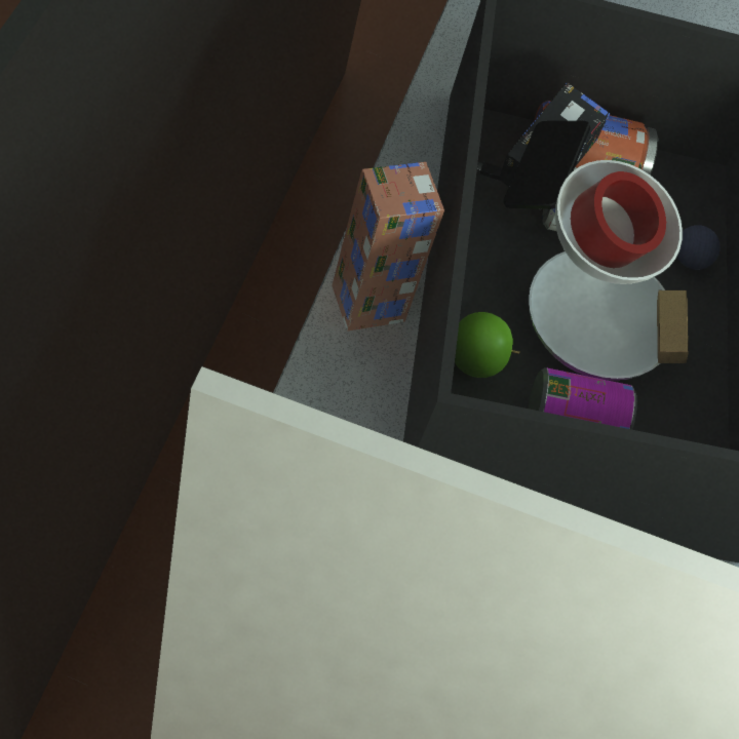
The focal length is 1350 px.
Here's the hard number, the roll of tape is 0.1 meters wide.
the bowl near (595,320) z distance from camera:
1.5 meters
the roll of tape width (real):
0.1 meters
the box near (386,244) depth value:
1.3 meters
